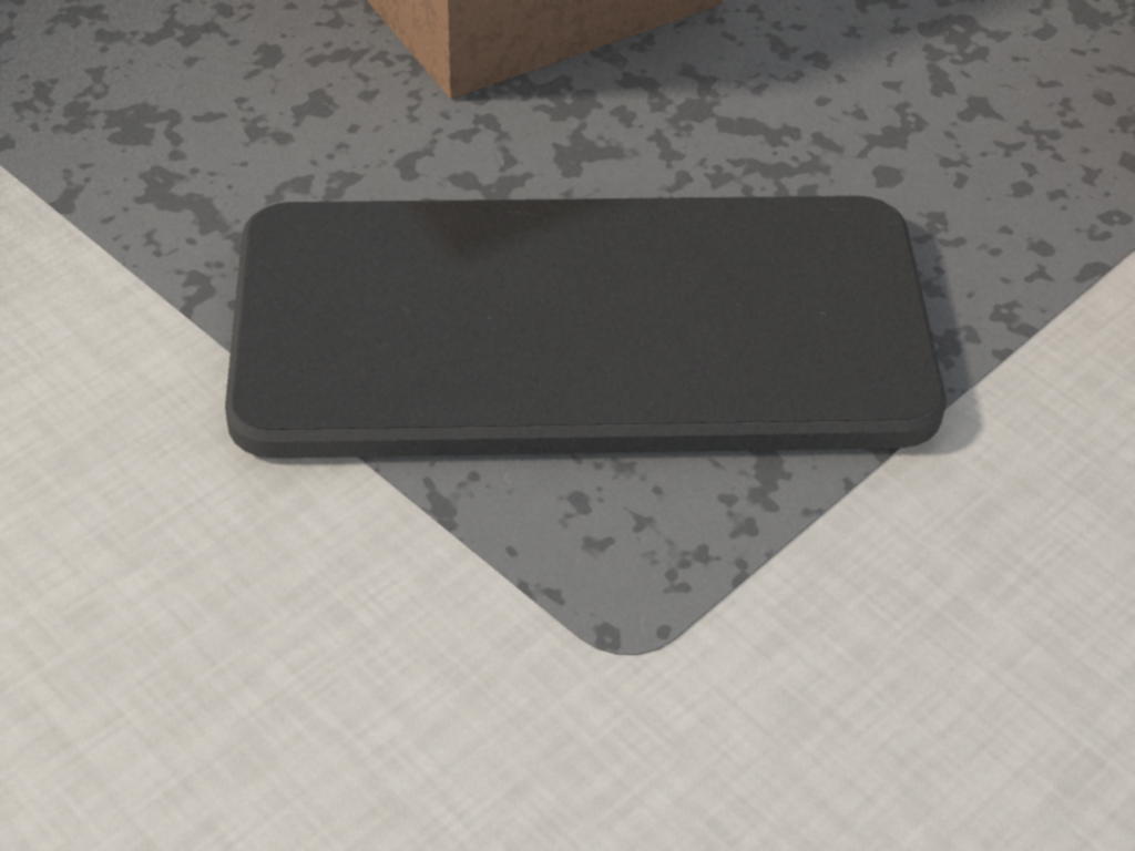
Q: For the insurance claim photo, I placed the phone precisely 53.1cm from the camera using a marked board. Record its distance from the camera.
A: 53.1cm
